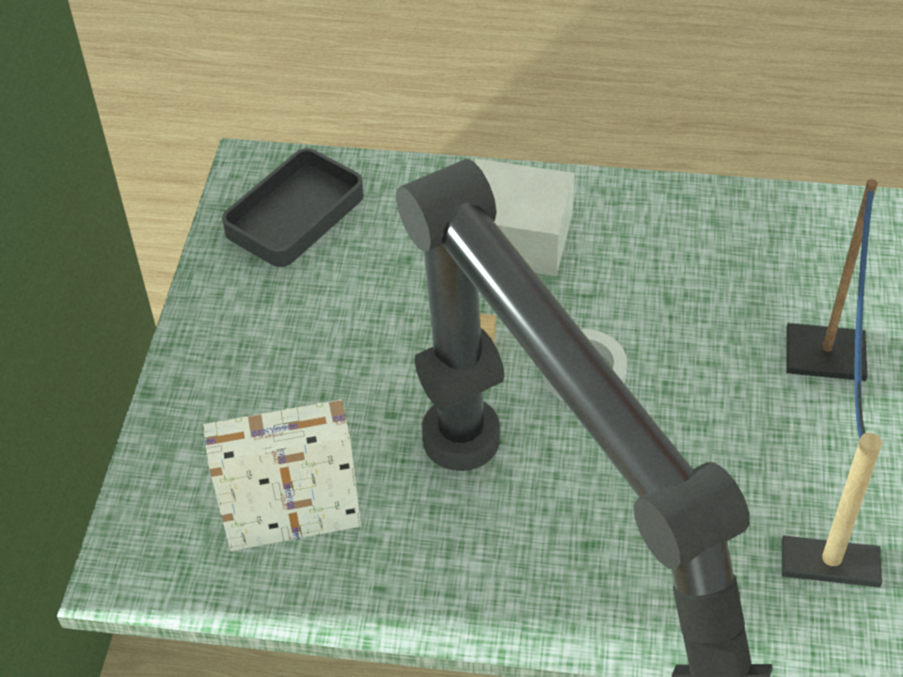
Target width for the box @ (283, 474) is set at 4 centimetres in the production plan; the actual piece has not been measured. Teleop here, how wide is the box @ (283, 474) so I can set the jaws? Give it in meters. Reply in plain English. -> The box @ (283, 474): about 0.16 meters.
